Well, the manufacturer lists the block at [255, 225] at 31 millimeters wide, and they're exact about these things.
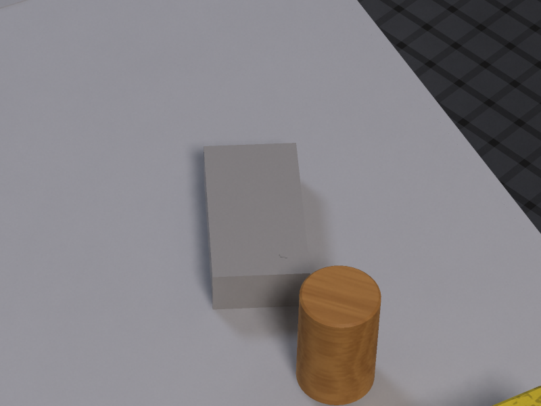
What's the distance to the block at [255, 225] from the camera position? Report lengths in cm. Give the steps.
True size ≈ 3.1 cm (from the question)
Edge pixels: (207, 229), (304, 222)
Size in pixels = √((304 - 207)² + (229 - 222)²) = 97 px
Focal length ≈ 2140 px
Depth = focal length × true size / size in pixels = 2140 × 3.1 / 97 = 68.4 cm
